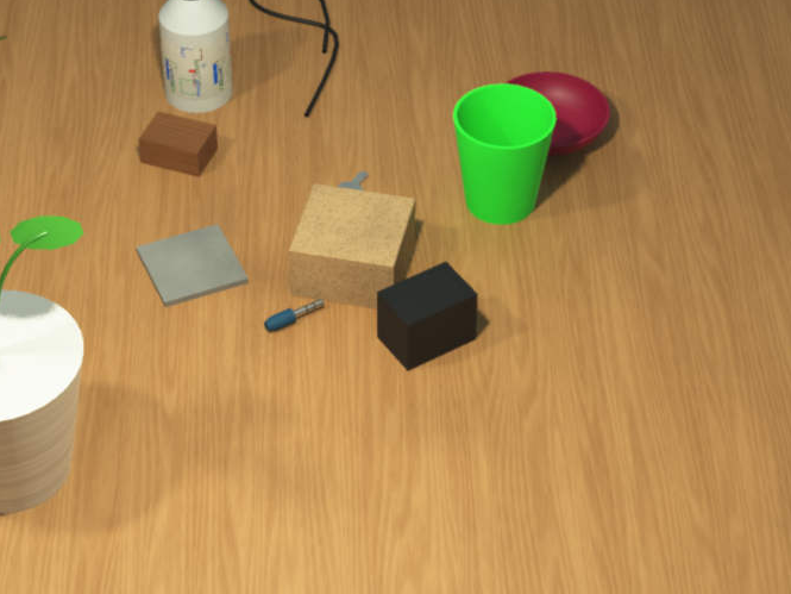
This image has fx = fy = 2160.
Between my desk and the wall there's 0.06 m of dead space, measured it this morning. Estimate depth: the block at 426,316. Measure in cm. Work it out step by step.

Actual size ≈ 9.0 cm
Opposite edges: (379, 337), (476, 293)
Size in pixels = √((476 - 379)² + (337 - 293)²) = 107 px
Depth = focal length × actual size / size in pixels = 2160 × 9.0 / 107 = 181.7 cm
